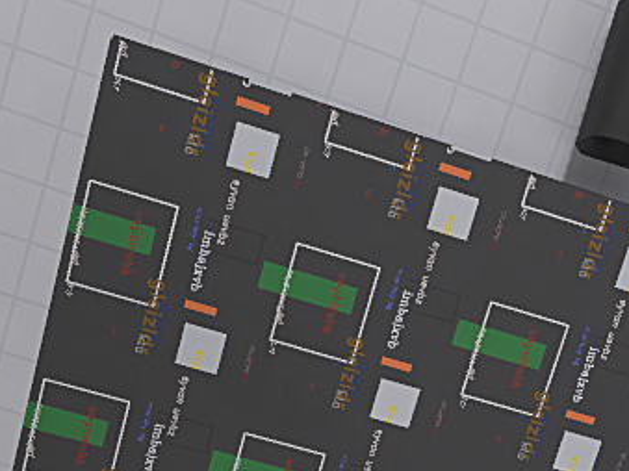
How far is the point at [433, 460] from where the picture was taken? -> 6.5 inches.
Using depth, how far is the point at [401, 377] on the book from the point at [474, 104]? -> 3.3 inches.
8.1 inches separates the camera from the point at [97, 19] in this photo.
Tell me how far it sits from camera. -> 8.1 inches.
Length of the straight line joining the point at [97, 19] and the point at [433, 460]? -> 5.9 inches.
